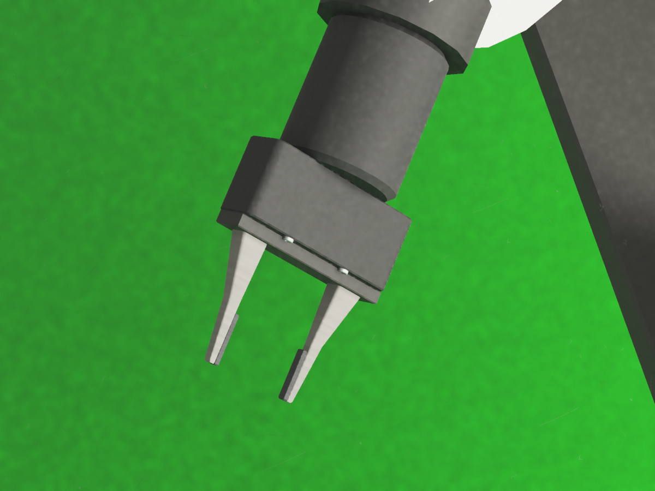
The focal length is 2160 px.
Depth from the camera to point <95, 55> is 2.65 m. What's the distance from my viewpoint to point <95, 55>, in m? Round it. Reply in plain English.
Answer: It's 2.65 m away.
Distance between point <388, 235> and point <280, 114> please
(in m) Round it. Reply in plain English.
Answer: 1.67 m
